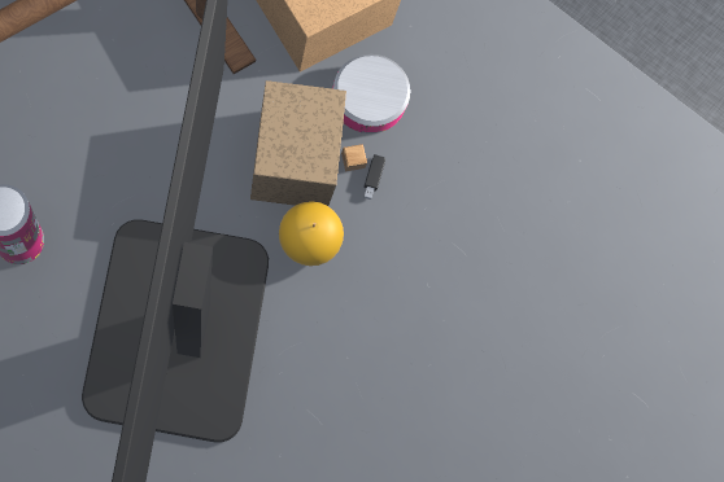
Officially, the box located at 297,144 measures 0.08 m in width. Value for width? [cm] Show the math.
Actual size ≈ 8.0 cm, as given
Answer: 8.0 cm
